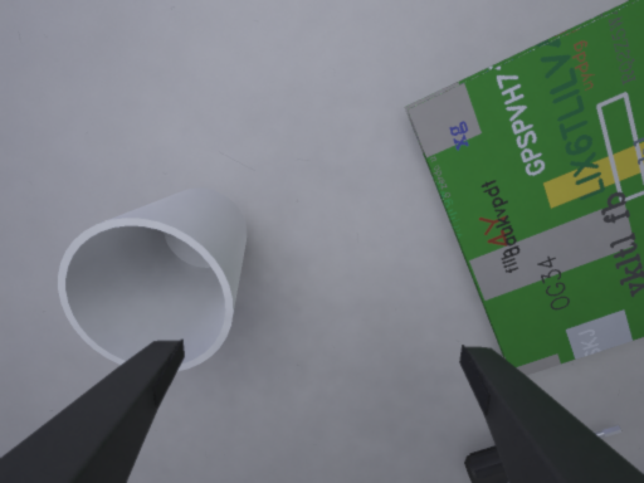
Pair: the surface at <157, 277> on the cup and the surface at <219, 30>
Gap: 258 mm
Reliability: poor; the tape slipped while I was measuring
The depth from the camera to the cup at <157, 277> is 232 mm.
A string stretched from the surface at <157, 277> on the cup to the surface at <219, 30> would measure 125 mm.
